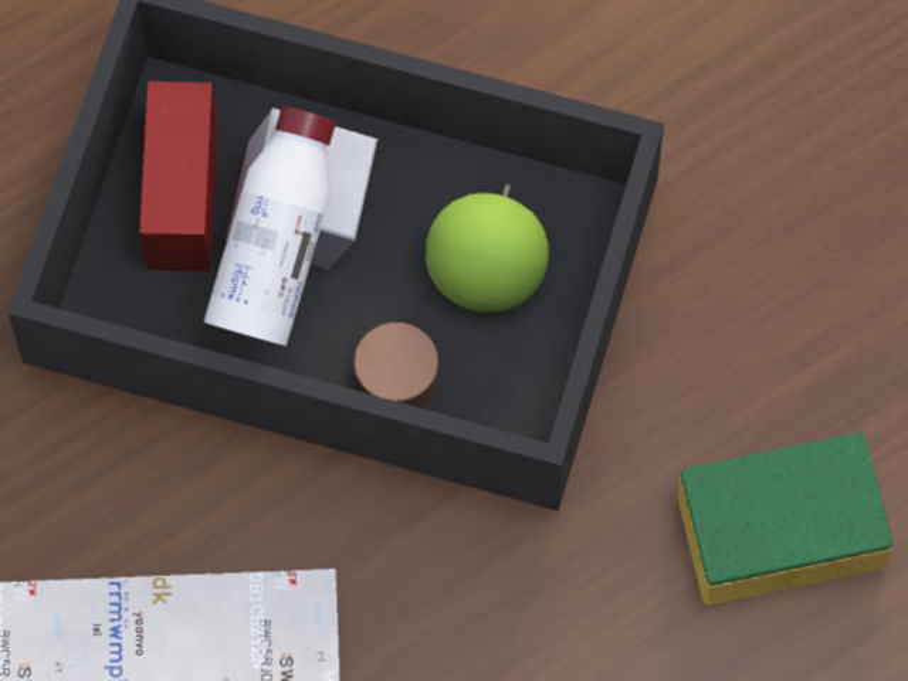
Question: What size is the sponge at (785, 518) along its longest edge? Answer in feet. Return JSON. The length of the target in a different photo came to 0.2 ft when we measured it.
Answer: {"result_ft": 0.3}

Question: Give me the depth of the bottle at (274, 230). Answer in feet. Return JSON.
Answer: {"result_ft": 6.9}

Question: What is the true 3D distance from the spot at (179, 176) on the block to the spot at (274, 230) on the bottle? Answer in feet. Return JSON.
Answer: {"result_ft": 0.3}

